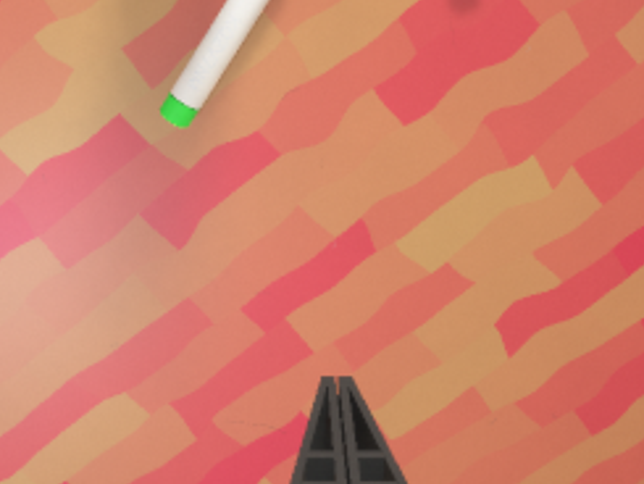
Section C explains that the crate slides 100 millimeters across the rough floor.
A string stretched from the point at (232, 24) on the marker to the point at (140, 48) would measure 53 millimeters.
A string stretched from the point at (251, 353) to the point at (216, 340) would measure 21 millimeters.
